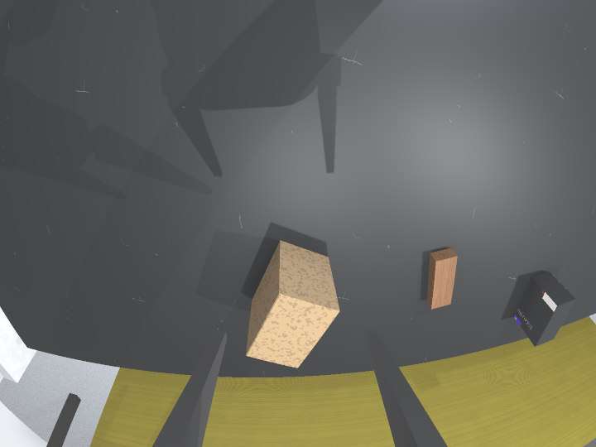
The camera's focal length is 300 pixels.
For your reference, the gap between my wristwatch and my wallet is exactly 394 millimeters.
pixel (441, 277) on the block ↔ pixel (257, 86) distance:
261 millimeters
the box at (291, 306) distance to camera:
225 millimeters
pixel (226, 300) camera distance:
321 millimeters
